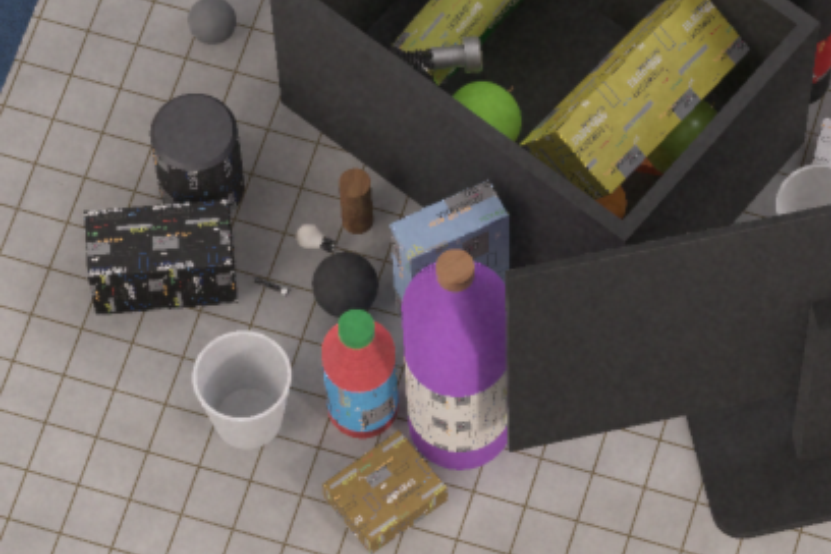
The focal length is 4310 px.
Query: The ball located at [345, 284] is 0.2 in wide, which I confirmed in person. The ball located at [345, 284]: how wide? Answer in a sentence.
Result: I think there's been a mix-up: it looks like 0.2 feet, not 0.2 in.
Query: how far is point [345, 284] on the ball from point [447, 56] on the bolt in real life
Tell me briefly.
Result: Roughly 0.7 feet.
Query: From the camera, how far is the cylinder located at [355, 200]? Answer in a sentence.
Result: It's roughly 12 feet from the lens.
